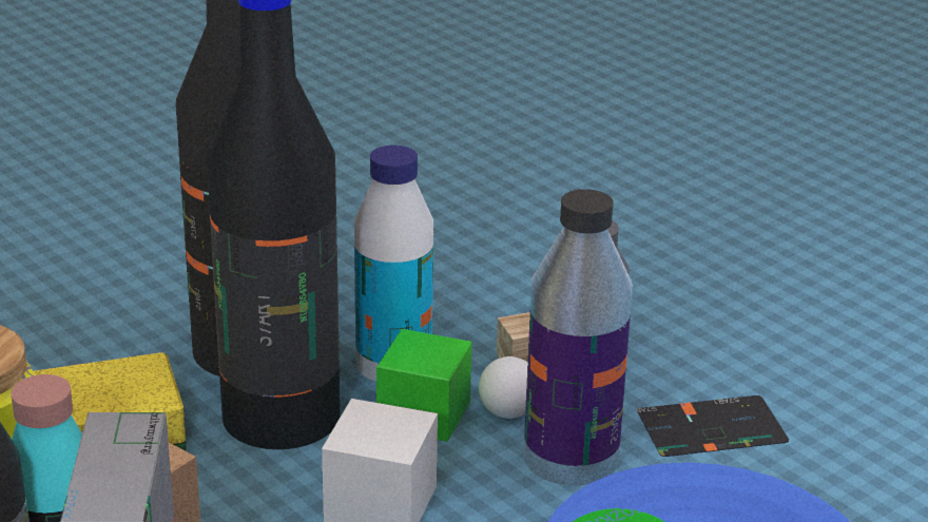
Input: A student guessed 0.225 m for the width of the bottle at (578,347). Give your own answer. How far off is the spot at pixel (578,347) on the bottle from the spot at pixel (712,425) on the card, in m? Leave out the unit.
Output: 0.152
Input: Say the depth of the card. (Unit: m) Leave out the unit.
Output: 1.164
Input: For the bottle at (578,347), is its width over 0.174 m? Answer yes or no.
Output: No
